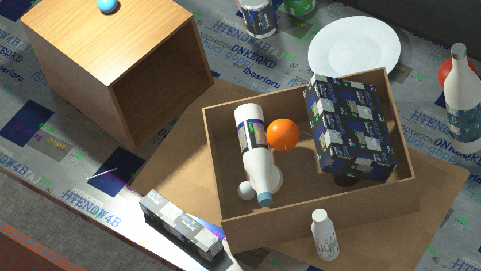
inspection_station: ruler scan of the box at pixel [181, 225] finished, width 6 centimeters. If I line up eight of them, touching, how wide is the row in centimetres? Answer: 48 centimeters
